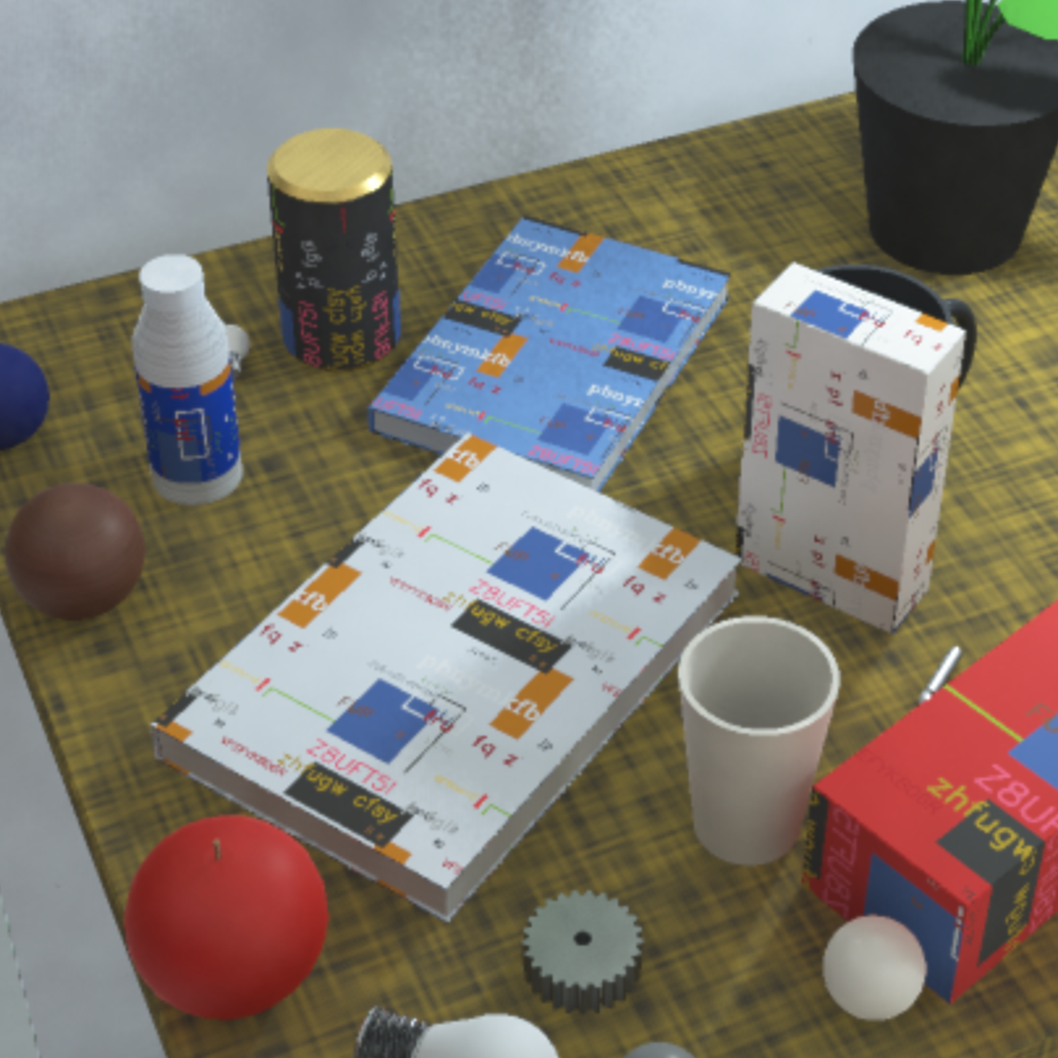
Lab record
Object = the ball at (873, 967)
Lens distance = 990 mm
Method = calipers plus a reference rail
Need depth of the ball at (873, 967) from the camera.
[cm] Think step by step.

Distance = 99.0 cm (as stated)
There's nothing to calculate: the depth is 99.0 cm.
